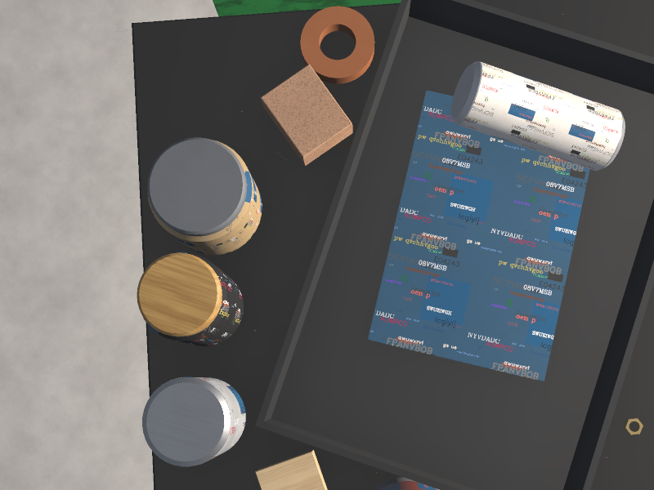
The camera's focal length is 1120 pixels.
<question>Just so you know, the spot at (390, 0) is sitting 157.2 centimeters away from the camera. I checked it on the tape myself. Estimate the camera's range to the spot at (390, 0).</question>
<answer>157.2 centimeters</answer>
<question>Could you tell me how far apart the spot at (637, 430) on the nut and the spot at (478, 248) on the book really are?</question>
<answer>17.1 centimeters</answer>
